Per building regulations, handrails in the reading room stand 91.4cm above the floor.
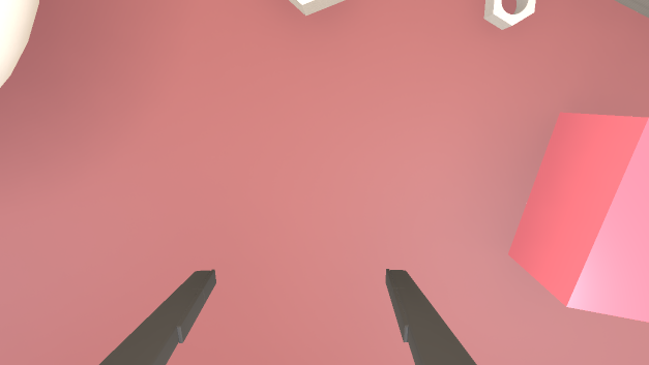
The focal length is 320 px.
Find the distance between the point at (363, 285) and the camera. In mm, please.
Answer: Approx. 136 mm
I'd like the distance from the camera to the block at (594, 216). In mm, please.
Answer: Approx. 94 mm
